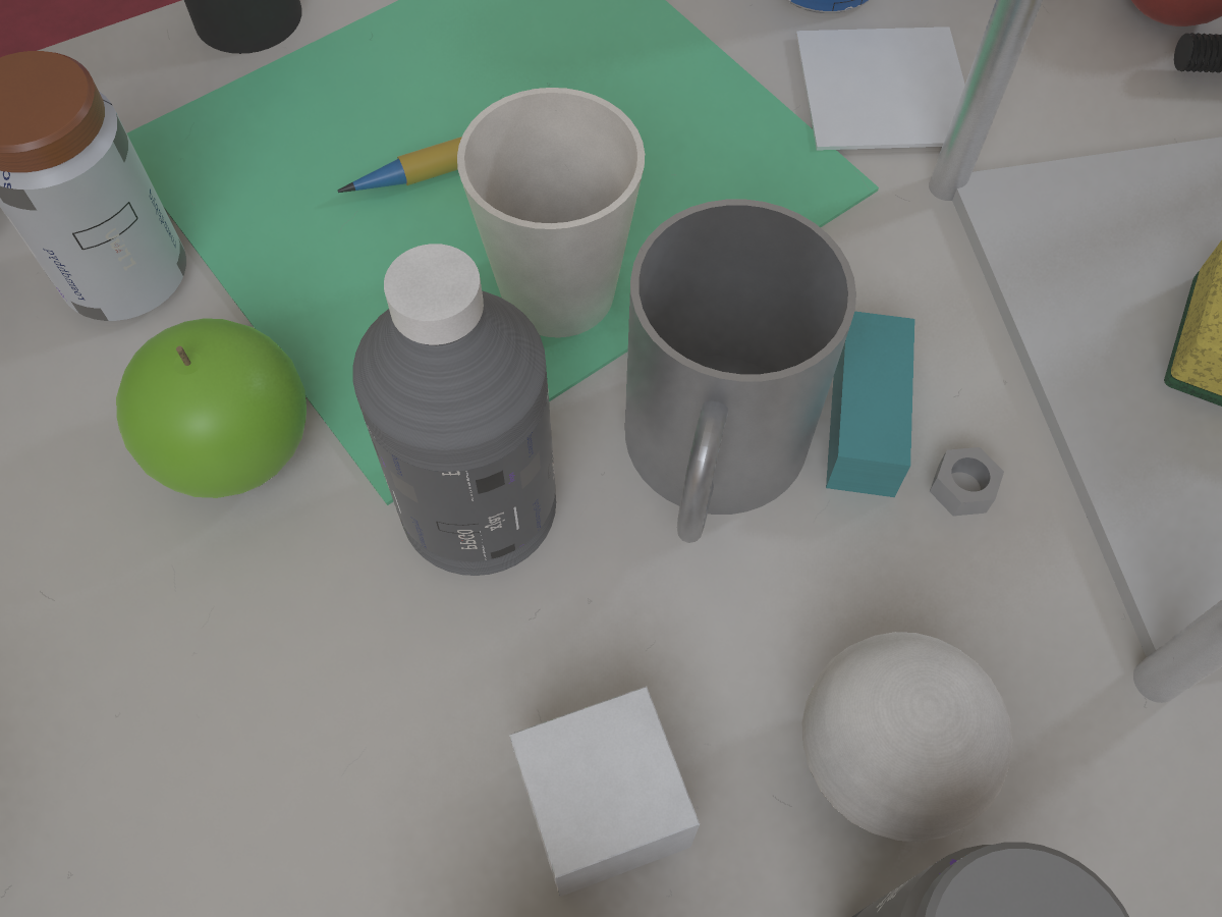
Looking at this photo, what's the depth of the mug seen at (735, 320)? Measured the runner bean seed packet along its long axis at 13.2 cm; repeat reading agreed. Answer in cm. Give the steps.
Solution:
True size ≈ 13.2 cm
Opposite edges: (734, 512), (746, 200)
Apparent size = √((746 − 734)² + (512 − 200)²) = 312 px
Focal length ≈ 1140 px
Distance from the camera = focal length × true size ÷ apparent size = 1140 × 13.2 ÷ 312 = 48.2 cm
